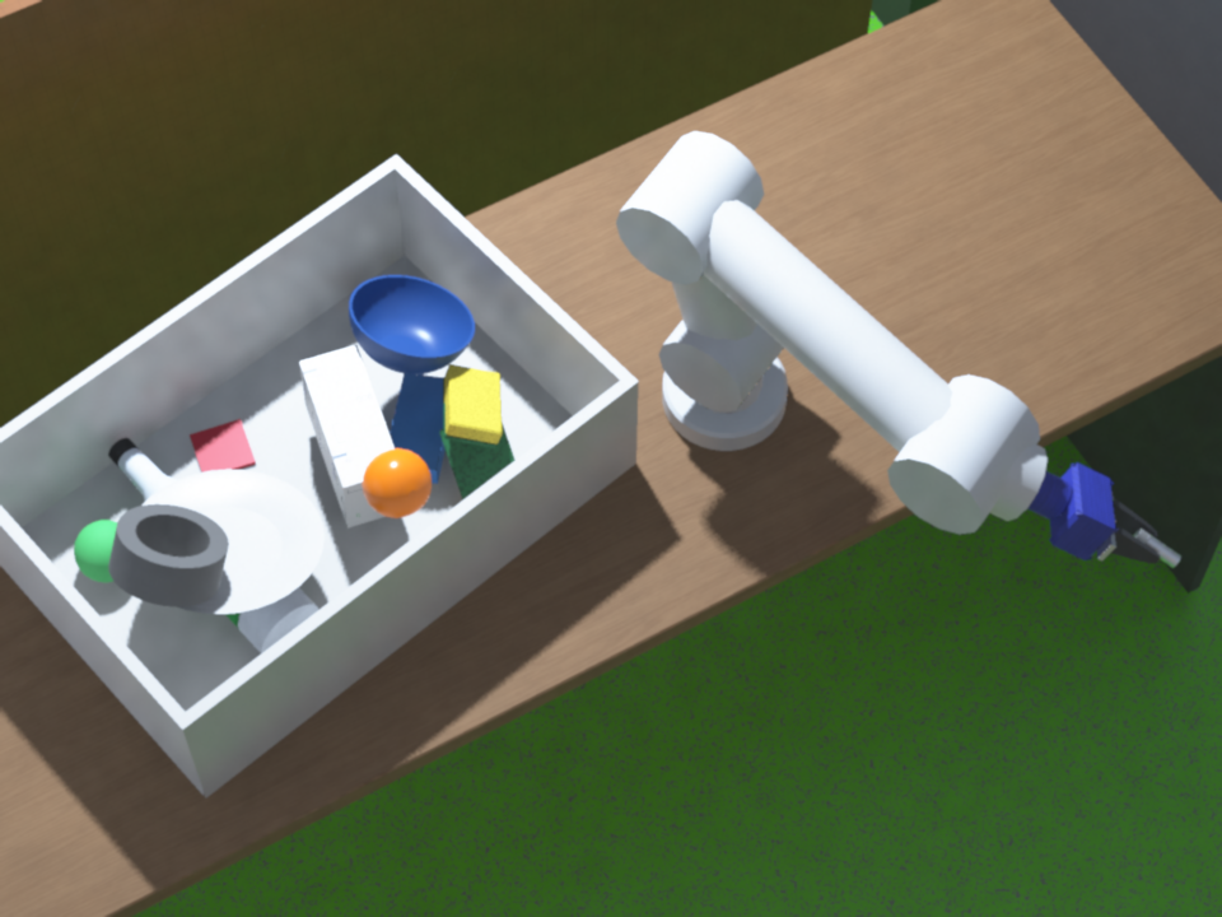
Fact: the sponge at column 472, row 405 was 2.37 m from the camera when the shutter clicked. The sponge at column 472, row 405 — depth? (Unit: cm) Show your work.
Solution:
Distance from the camera = 237.0 cm, as given
There's nothing to calculate: the depth is 237.0 cm.
